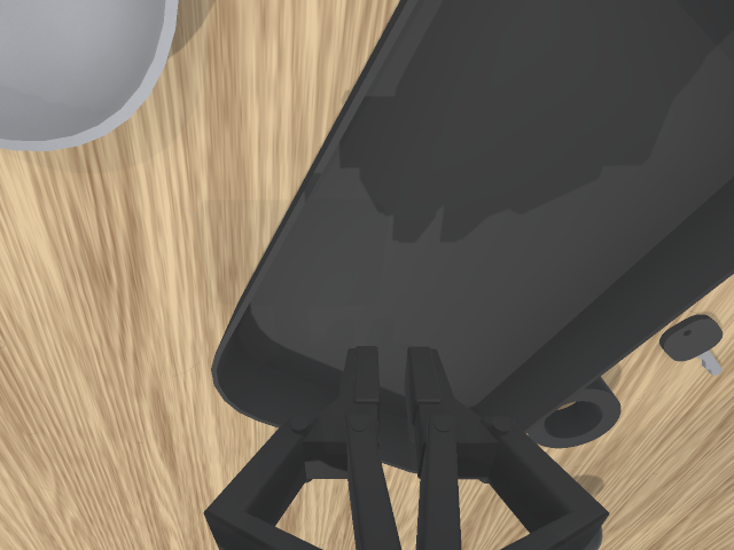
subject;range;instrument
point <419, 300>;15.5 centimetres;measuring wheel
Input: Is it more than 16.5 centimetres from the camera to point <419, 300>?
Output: No
